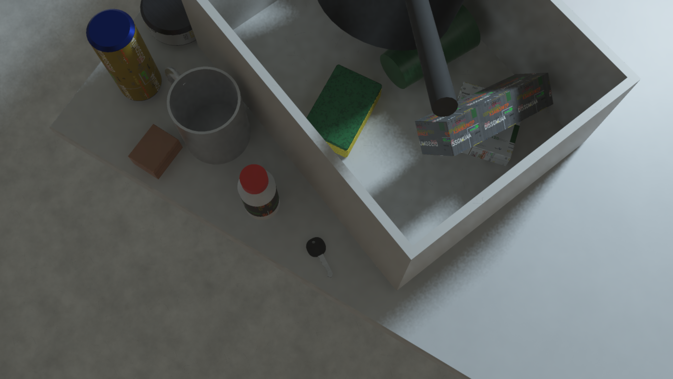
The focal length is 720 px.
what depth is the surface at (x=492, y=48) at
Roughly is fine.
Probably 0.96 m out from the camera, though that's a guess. 0.91 m
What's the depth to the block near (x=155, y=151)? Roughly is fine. 0.85 m
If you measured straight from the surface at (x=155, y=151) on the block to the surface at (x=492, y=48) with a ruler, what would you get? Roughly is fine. 0.44 m
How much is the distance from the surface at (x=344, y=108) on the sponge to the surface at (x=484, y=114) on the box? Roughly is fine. 0.18 m
